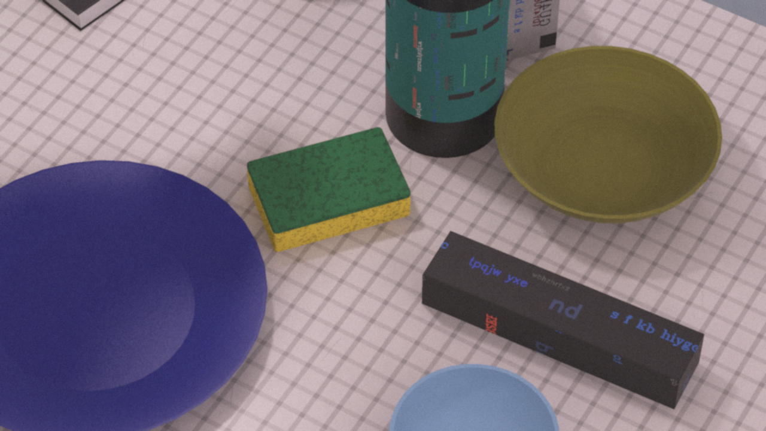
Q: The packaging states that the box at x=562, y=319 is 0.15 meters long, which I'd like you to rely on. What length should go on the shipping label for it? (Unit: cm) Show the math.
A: Physical span = 15.0 cm (given)
Answer: 15.0 cm
